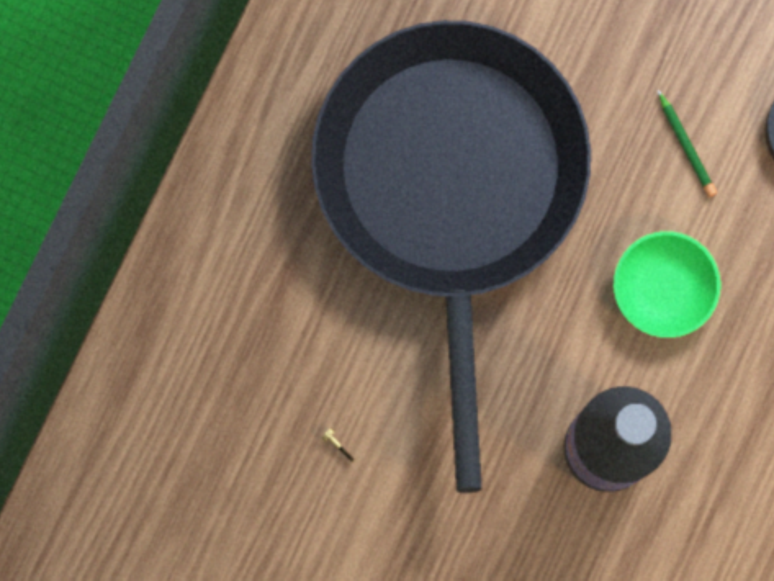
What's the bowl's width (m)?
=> 0.09
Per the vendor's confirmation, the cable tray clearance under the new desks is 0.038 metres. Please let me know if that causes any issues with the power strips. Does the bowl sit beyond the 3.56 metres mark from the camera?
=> nope
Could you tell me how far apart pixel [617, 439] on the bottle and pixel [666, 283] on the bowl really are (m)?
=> 0.31
